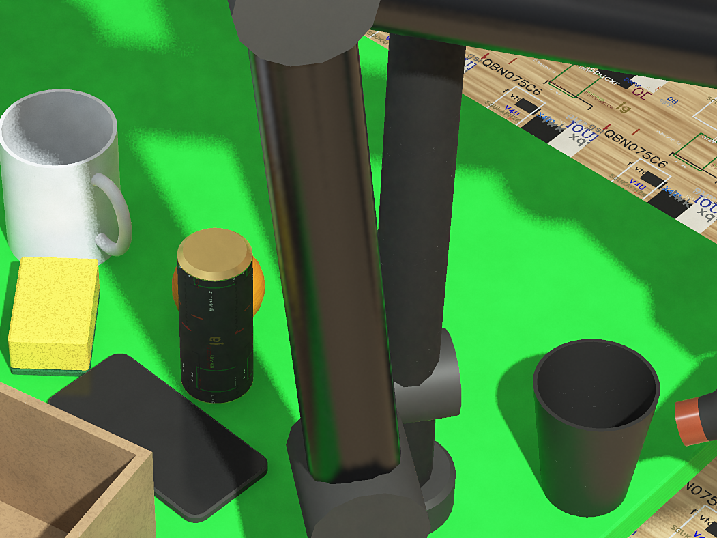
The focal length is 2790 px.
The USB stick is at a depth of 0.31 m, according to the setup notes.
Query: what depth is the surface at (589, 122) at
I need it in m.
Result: approx. 3.42 m
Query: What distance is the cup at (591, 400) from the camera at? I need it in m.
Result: approx. 1.97 m
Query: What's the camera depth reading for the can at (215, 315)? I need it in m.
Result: approx. 1.96 m
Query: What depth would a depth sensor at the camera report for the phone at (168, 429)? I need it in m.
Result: approx. 2 m
